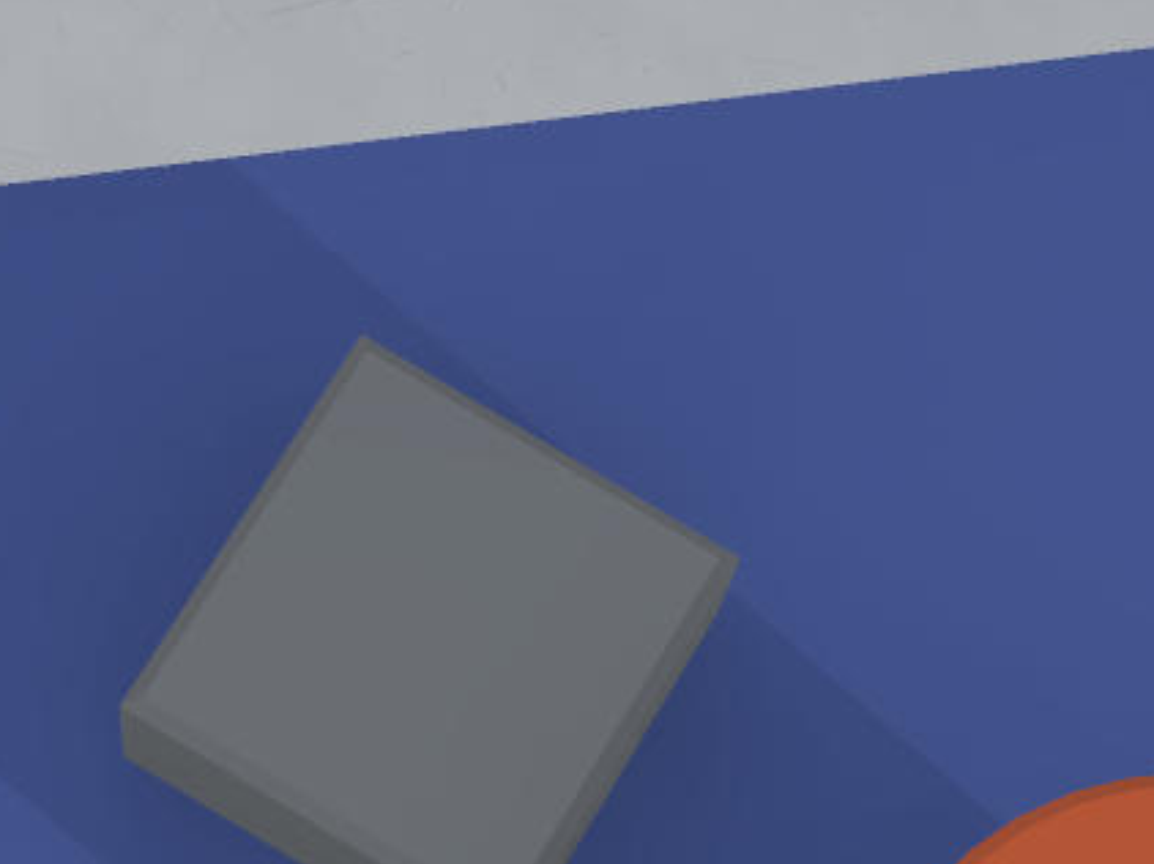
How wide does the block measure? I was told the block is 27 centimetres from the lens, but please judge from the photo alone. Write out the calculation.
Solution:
Depth ≈ 33.4 cm
Edges: (231, 536), (620, 771)
Span in the image = √((620 − 231)² + (771 − 536)²) = 454 px
Focal length ≈ 4430 px
Actual span = depth × span in the image / focal length = 33.4 × 454 / 4430 = 3.4 cm
